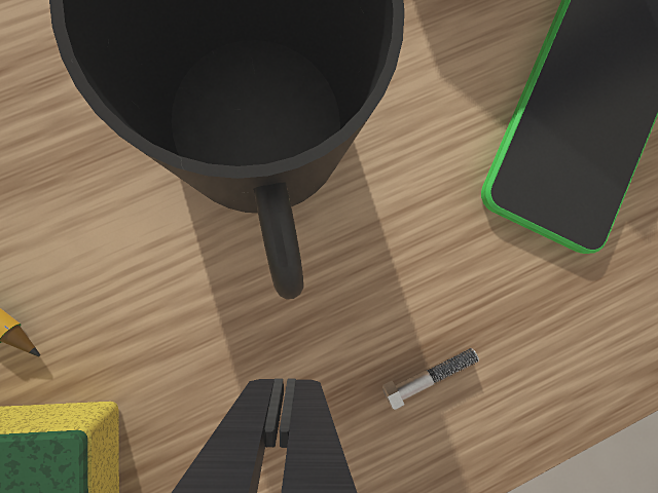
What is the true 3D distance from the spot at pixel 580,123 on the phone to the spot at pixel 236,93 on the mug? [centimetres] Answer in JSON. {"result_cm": 17.4}
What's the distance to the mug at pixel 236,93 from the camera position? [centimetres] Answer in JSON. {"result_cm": 20.2}
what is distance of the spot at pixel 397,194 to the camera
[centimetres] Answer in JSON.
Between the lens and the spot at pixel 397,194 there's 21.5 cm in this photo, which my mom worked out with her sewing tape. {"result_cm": 21.5}
